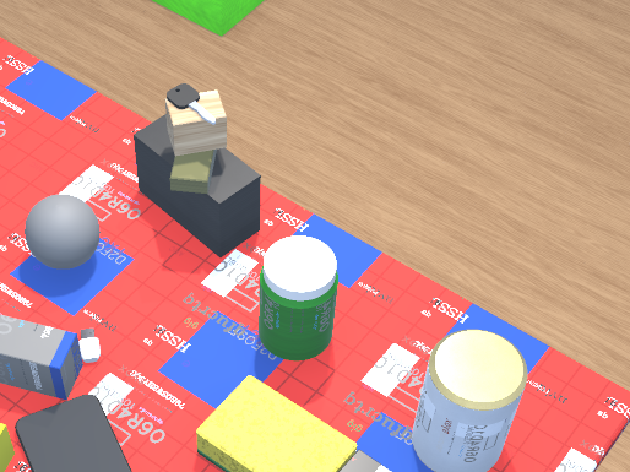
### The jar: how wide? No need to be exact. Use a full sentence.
The span of the jar from edge to edge is 6cm.

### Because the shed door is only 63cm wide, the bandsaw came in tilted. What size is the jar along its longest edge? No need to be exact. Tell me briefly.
The overall length of the jar works out to 11cm.

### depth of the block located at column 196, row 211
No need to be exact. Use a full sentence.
Measured from the camera, the block located at column 196, row 211 is 105cm away.

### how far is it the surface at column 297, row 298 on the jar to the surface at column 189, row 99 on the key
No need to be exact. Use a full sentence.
The vector from the surface at column 297, row 298 on the jar to the surface at column 189, row 99 on the key has a length of 21cm.

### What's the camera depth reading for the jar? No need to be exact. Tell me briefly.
The depth of the jar is 93cm.

